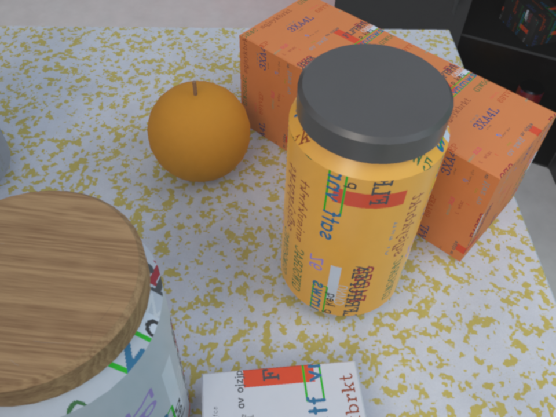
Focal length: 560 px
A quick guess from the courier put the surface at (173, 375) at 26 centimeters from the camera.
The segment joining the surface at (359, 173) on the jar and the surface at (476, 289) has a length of 15.3 centimeters.
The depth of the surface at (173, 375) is 23.2 centimeters.
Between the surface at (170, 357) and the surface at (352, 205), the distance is 9.9 centimeters.
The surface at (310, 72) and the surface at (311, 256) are 9.4 centimeters apart.
